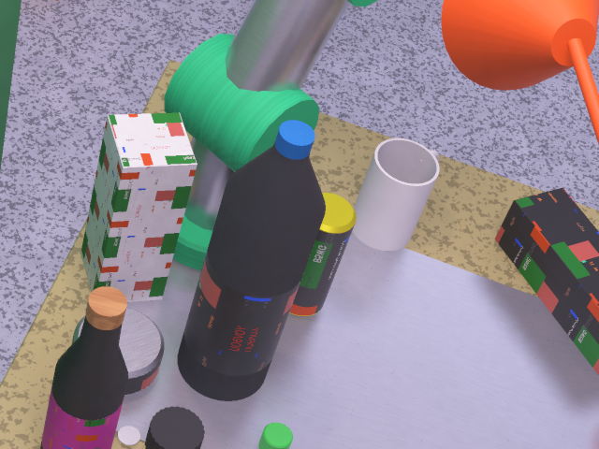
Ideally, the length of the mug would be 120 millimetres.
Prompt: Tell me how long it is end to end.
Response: 121 millimetres

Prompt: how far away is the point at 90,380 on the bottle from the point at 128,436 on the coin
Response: 173 millimetres

